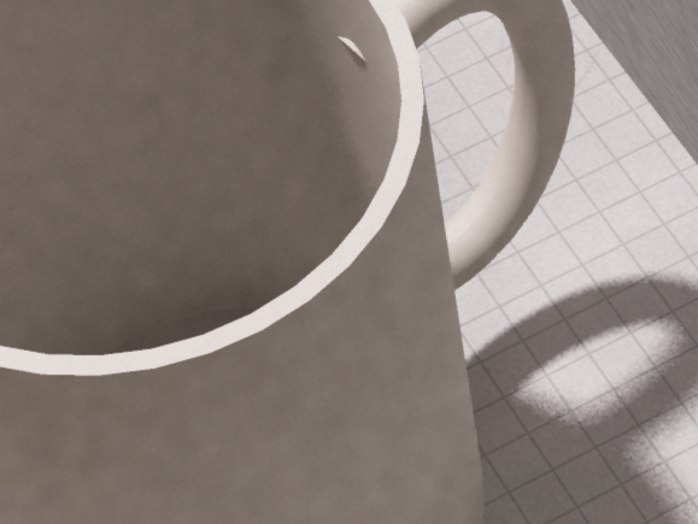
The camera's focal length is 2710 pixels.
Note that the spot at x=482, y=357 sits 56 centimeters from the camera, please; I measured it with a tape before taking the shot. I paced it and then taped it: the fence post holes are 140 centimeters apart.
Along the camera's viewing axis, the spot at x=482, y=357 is 56 centimeters out.
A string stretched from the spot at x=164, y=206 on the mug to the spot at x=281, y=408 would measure 11.3 centimeters.
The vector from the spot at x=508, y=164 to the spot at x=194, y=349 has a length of 13.3 centimeters.
